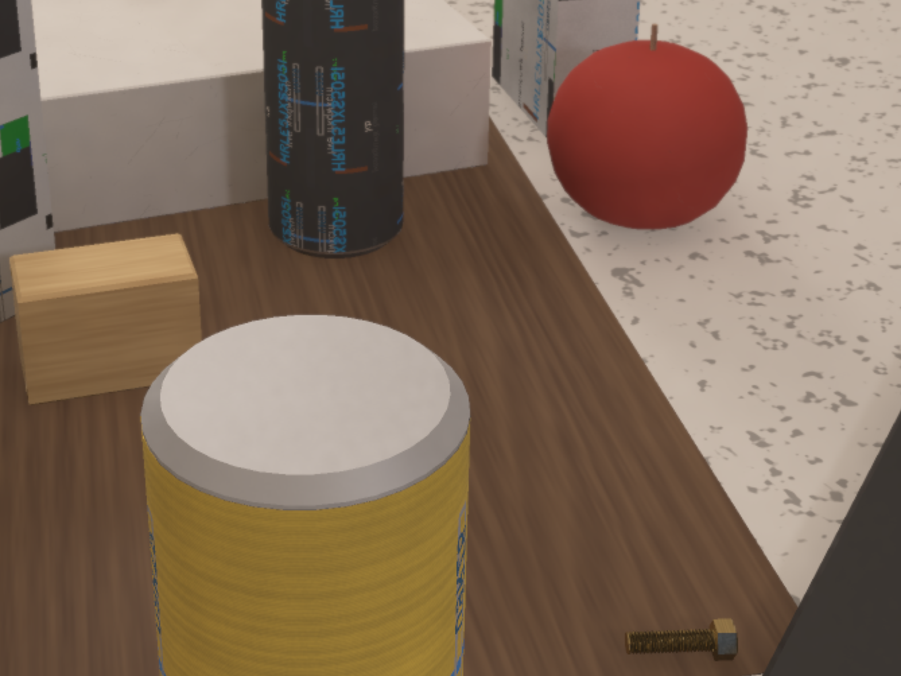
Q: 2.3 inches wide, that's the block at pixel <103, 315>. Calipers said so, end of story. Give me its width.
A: 2.3 inches
